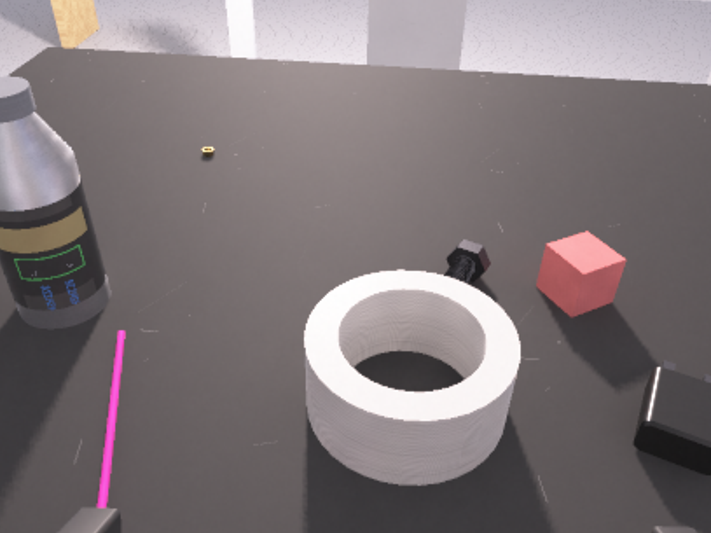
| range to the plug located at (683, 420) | 12.7in. |
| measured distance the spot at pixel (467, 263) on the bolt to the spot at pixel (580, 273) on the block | 2.9in. |
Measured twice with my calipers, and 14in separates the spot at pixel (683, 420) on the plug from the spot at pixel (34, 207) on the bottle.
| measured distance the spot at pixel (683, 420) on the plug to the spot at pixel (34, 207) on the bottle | 14in. |
